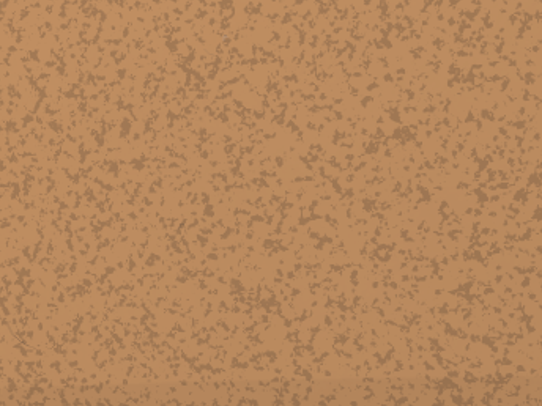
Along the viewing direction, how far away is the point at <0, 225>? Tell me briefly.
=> Roughly 151 millimeters from the viewpoint.
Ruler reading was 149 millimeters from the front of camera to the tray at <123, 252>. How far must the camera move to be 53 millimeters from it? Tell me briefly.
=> That would be 96 millimeters.
